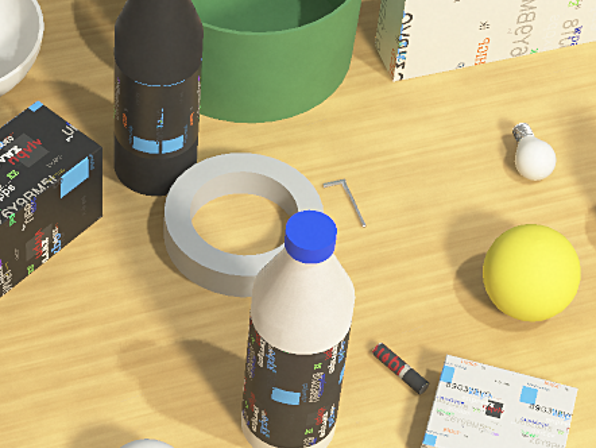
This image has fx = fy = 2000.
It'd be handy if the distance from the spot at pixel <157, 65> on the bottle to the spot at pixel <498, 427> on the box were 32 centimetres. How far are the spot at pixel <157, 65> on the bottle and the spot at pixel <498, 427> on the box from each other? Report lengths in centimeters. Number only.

32.6

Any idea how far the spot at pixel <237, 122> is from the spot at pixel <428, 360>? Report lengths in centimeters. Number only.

24.8

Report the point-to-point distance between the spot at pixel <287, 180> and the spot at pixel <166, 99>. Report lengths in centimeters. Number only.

11.7

